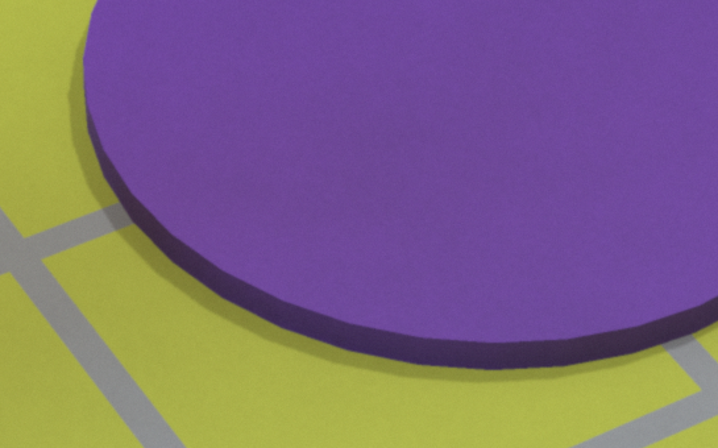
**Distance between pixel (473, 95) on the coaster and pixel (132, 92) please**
3.7 centimetres

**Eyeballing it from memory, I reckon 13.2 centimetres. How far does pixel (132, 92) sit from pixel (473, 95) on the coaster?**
3.7 centimetres

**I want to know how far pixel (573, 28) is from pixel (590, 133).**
1.7 centimetres

